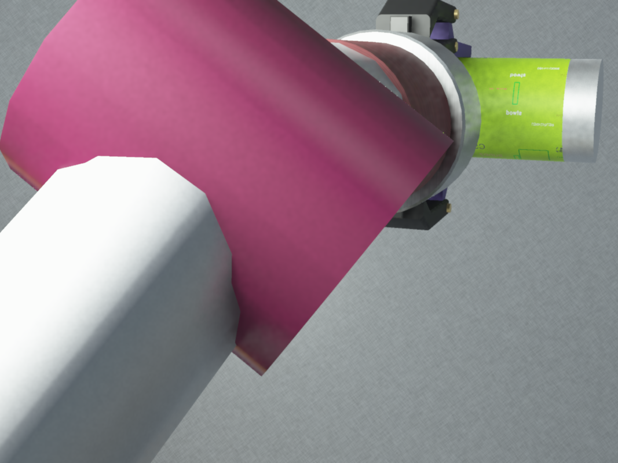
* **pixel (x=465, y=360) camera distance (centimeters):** 143.4
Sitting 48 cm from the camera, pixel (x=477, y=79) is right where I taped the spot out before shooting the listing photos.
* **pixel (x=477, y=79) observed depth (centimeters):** 48
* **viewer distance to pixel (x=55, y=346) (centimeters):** 19.8
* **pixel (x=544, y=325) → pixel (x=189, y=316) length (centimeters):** 129
